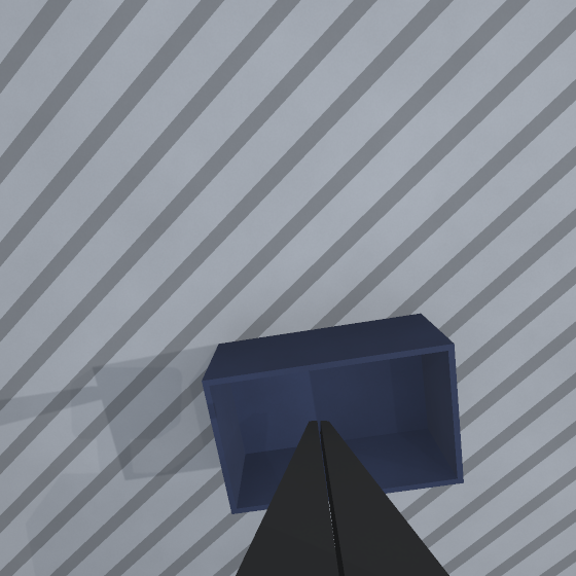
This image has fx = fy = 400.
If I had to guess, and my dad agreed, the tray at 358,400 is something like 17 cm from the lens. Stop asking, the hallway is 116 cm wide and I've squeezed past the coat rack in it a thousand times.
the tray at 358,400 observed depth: 20 cm
